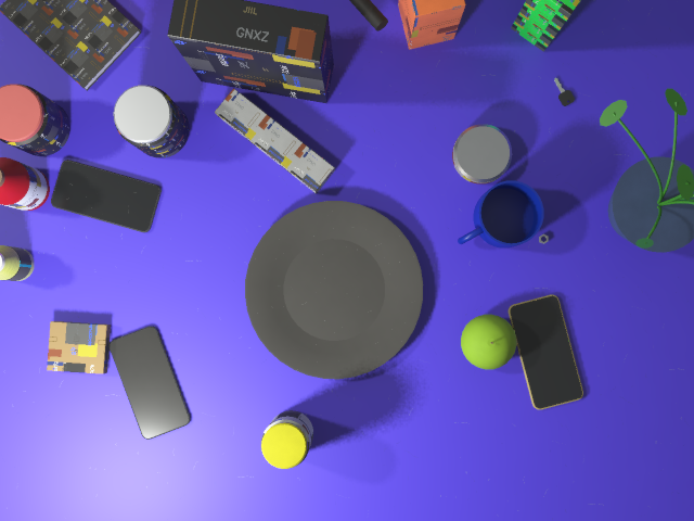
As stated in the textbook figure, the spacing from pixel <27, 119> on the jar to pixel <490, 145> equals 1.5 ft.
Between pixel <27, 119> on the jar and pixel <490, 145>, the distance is 1.5 ft.
